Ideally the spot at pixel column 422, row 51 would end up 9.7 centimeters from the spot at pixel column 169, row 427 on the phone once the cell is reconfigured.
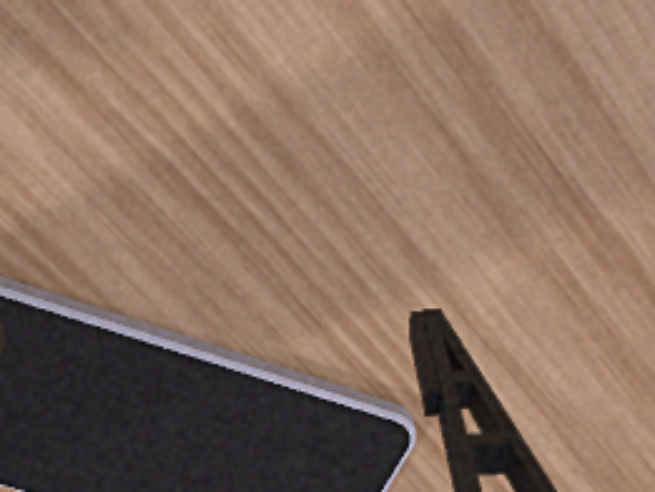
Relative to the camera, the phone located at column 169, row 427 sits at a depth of 34.3 centimeters.
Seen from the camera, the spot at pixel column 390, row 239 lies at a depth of 32.1 centimeters.
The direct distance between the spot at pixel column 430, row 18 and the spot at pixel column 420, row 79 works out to 1.7 centimeters.
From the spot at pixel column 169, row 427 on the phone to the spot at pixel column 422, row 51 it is 14.5 centimeters.
